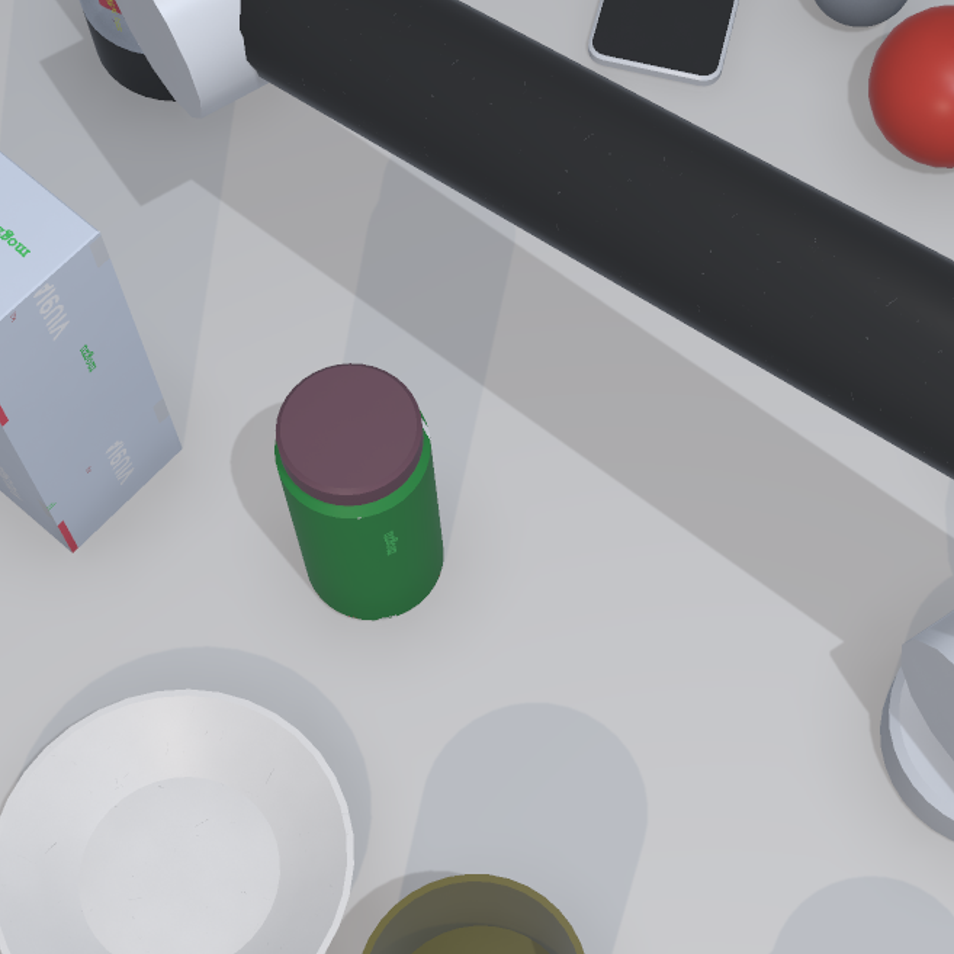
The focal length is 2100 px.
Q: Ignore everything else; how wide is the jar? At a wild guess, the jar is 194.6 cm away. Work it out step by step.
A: Distance from the camera ≈ 85.8 cm
Endpoints: (289, 509), (432, 474)
Apparent size = √((432 − 289)² + (509 − 474)²) = 147 px
Actual size = distance from the camera × apparent size ÷ focal length = 85.8 × 147 ÷ 2100 = 6.0 cm
